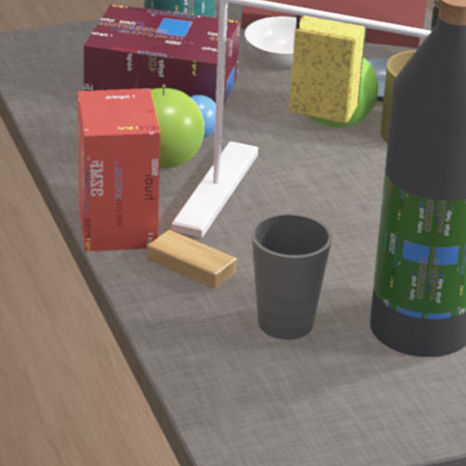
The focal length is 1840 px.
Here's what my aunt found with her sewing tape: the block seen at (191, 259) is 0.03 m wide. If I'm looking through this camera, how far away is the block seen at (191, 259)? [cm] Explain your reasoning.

Physical size = 3.0 cm (given)
Opposite edges: (184, 276), (198, 243)
Apparent size = sqrt((198 - 184)^2 + (276 - 243)^2) = 36 px
Distance = focal length * physical size / apparent size = 1840 * 3.0 / 36 = 153.3 cm
